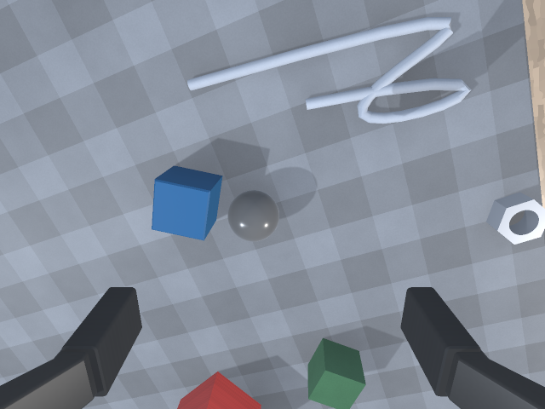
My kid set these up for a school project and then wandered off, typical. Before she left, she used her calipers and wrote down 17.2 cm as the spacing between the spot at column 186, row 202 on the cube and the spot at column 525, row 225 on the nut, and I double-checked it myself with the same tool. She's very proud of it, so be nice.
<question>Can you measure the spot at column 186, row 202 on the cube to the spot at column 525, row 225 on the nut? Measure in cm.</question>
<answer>Based on your figure, 17.2 cm.</answer>
